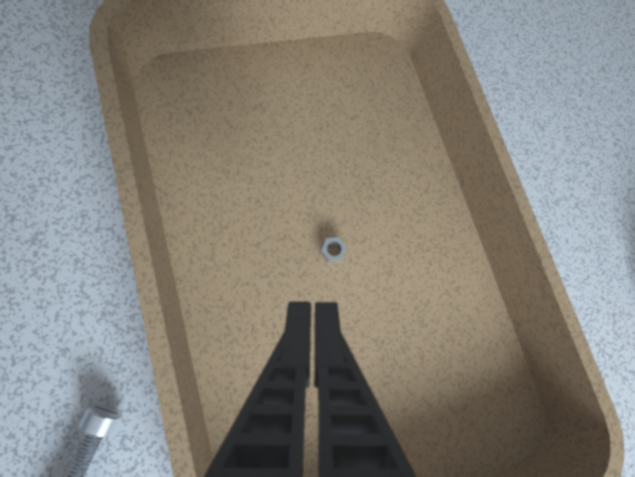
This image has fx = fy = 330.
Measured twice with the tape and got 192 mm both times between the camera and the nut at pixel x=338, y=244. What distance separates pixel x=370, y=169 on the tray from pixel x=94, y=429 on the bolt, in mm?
~194 mm
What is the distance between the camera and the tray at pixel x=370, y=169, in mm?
~212 mm
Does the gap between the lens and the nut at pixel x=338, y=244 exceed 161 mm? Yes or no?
yes
